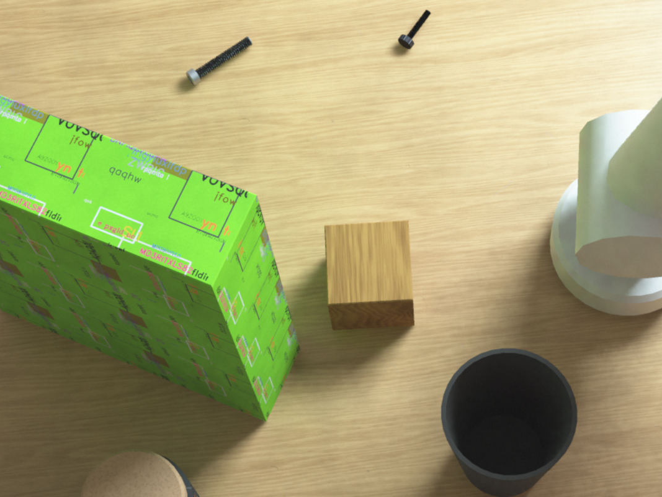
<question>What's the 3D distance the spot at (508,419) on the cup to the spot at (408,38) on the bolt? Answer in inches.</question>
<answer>11.6</answer>
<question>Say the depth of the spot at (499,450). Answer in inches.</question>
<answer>44.3</answer>
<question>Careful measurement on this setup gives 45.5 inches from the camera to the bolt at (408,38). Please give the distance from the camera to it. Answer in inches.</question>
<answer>45.5</answer>
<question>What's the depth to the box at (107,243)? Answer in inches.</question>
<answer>32.9</answer>
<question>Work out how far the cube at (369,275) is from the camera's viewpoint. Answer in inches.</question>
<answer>41.4</answer>
